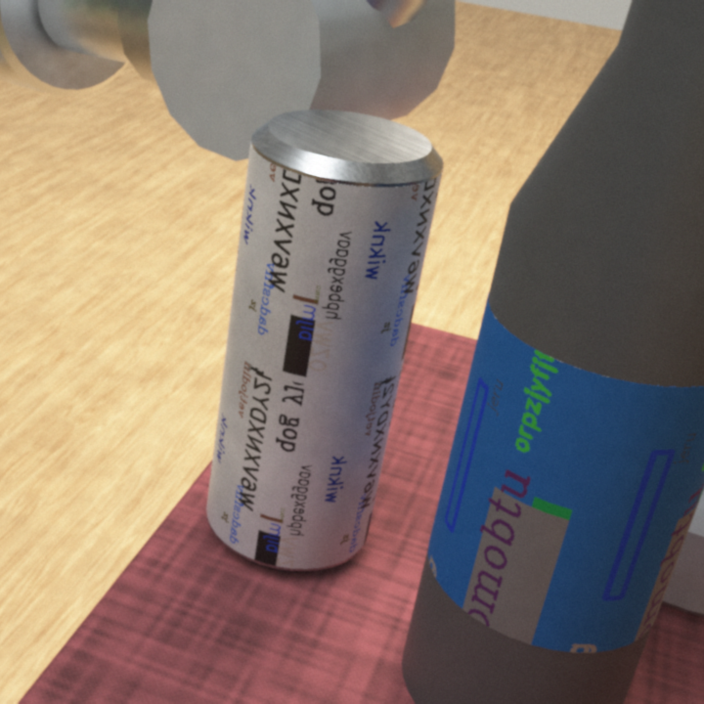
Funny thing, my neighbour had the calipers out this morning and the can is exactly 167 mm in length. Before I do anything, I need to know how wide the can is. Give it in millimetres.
61 mm.

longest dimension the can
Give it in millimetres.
167 mm.

